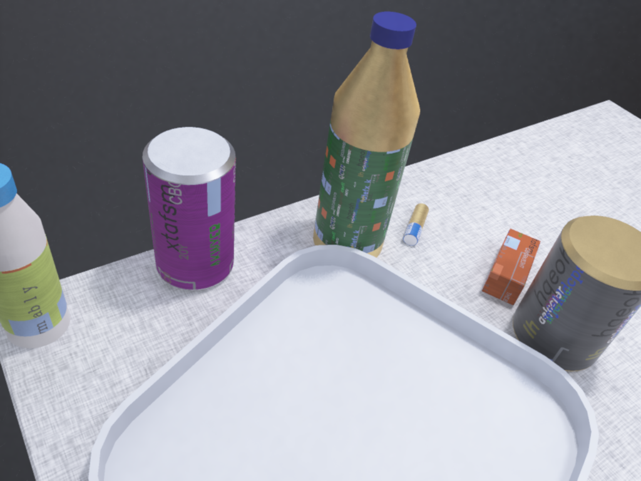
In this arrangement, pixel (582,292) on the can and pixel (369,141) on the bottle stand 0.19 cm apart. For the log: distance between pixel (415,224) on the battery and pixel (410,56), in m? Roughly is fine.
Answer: 2.56 metres
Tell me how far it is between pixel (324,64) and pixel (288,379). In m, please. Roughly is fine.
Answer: 2.51 metres
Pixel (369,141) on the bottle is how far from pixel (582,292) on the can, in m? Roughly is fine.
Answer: 0.19 cm can't be right. It looks like about 0.19 metres.
